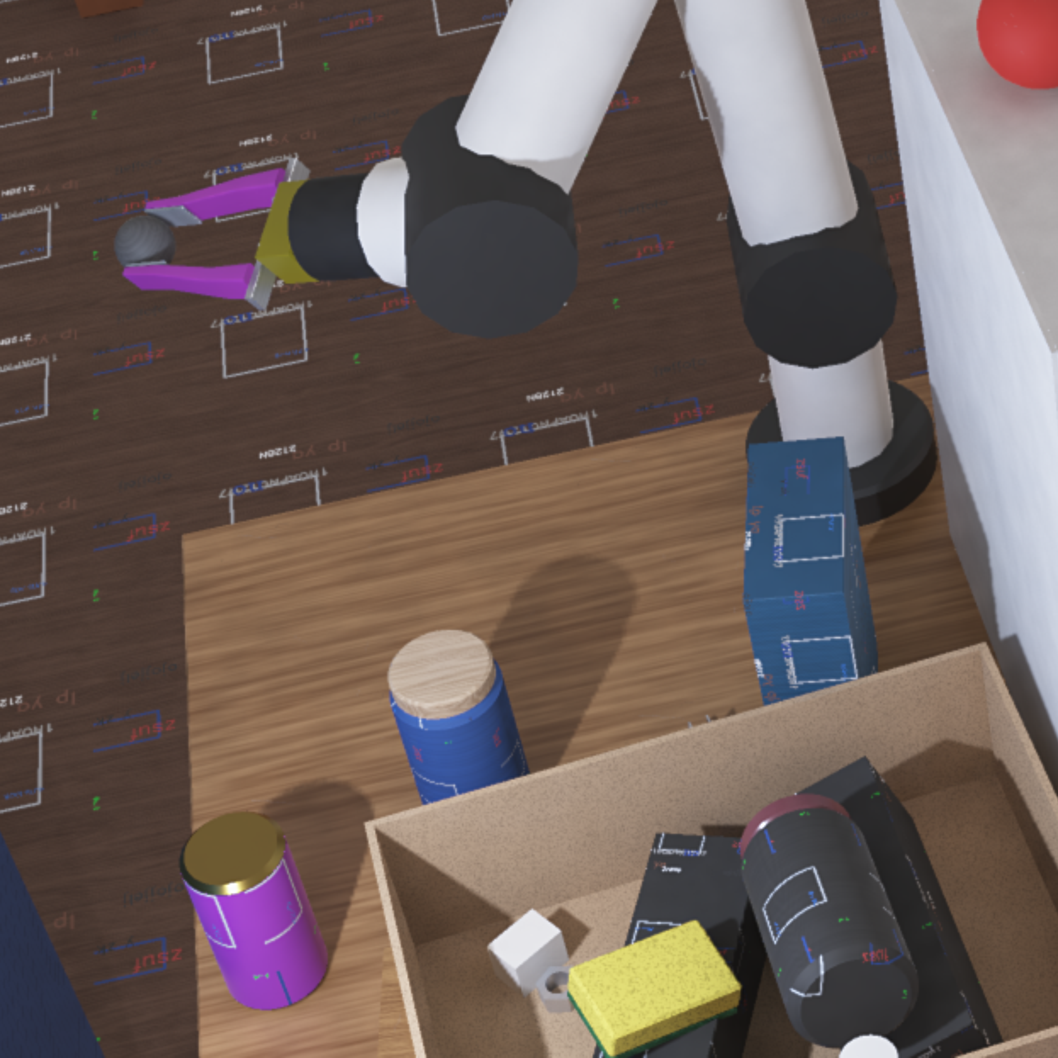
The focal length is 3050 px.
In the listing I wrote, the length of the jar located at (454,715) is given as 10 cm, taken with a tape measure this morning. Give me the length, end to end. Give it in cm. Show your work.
True size ≈ 10.0 cm (given)
There's nothing to calculate: the length is 10.0 cm.
